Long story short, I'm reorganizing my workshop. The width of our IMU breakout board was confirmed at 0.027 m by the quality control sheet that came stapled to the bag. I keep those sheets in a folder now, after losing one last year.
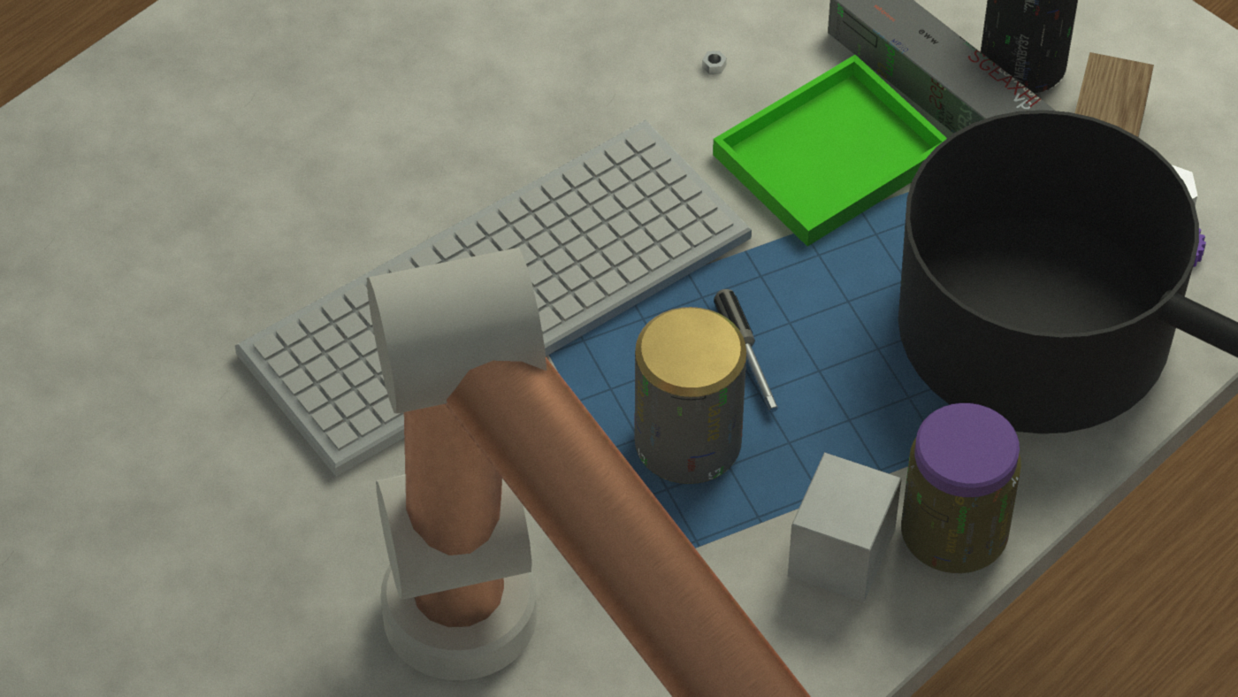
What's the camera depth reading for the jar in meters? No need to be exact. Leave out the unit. 2
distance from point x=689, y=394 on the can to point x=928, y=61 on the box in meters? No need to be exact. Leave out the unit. 0.4
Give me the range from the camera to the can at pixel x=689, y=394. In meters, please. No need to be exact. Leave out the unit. 2.1
